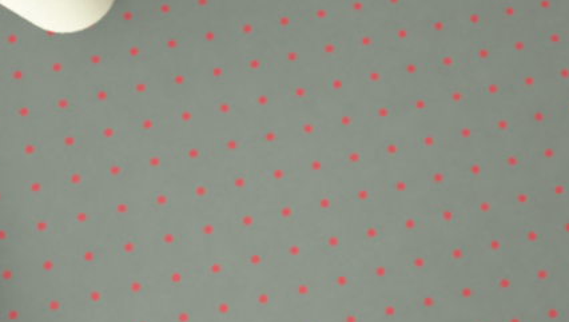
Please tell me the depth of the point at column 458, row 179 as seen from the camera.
0.316 metres.
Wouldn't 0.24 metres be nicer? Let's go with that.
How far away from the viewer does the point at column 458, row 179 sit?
0.316 metres.
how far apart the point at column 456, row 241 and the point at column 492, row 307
0.034 metres.
